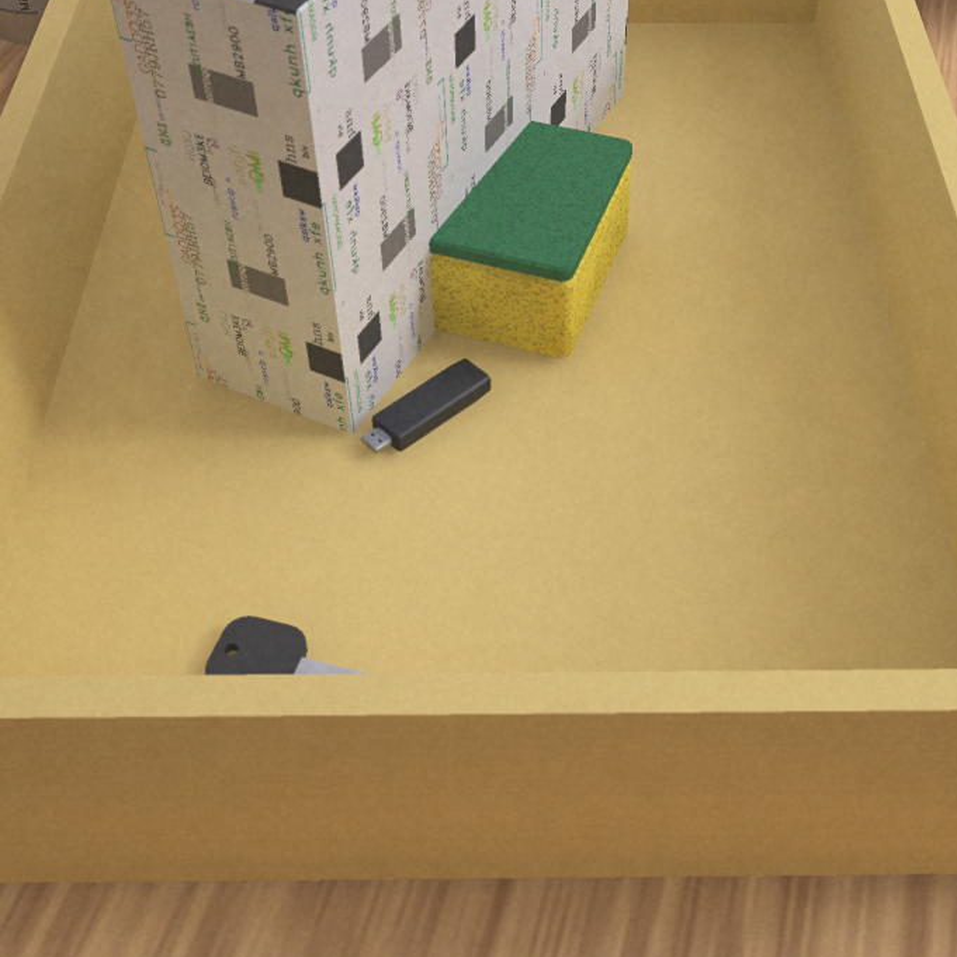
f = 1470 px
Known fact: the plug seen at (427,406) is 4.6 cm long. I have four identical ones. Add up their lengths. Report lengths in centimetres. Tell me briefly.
That comes to 18.4 cm.
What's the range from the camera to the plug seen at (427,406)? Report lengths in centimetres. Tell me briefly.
It's 46.7 cm away.
